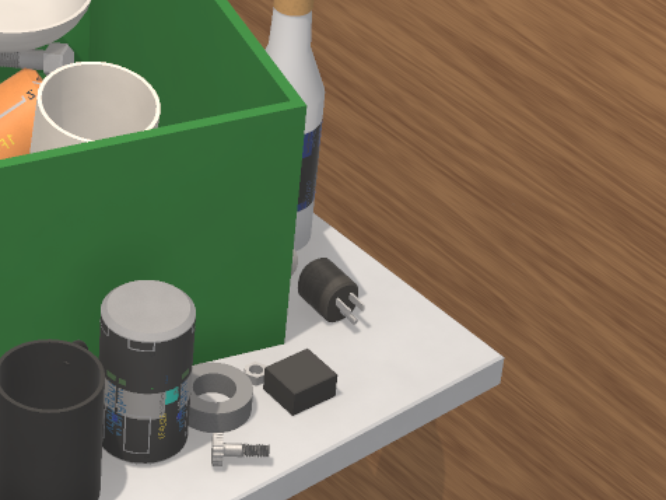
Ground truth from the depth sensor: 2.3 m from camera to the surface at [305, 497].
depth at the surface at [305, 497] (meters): 2.3
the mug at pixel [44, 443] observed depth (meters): 1.5
